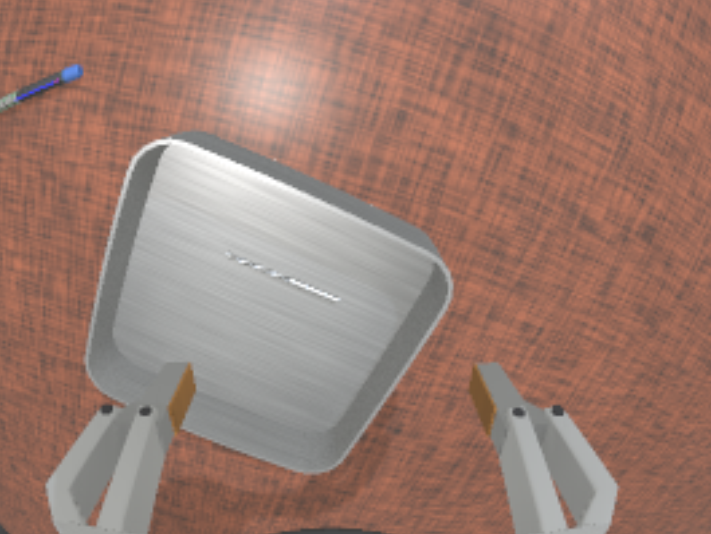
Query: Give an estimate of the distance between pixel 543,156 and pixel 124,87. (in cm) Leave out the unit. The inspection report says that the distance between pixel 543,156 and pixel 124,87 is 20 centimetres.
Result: 20
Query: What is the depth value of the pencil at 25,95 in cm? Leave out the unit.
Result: 17.1
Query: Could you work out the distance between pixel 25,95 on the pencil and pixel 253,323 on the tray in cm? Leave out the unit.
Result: 16.9
